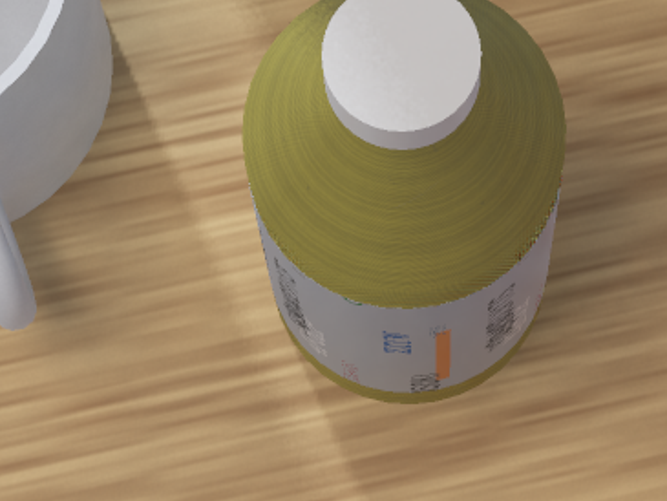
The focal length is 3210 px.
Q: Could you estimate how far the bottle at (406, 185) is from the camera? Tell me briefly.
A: About 0.626m from the camera.
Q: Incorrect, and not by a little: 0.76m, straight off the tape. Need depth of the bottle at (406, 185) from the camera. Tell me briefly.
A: That's given as 0.76m.
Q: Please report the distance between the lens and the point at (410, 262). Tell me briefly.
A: It's 0.779m away.
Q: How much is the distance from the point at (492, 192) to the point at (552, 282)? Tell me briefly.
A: I get 0.17m.
